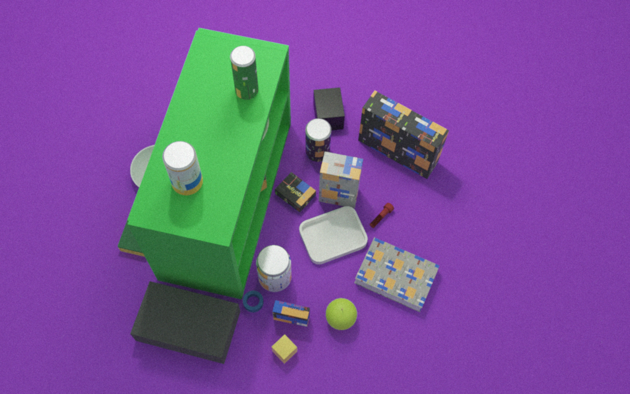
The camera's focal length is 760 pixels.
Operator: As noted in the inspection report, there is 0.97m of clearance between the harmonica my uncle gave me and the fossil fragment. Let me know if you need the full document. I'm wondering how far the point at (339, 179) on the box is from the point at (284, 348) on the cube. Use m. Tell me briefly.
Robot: They're about 0.42m apart.
